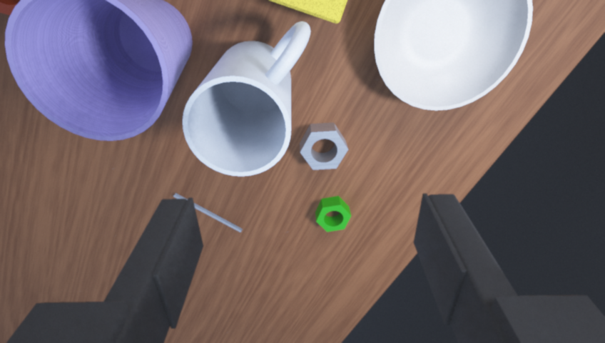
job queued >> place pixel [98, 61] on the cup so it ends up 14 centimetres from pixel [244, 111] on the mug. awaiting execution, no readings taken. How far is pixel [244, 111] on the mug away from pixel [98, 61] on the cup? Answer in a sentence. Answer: My estimate is 11.8 centimetres.
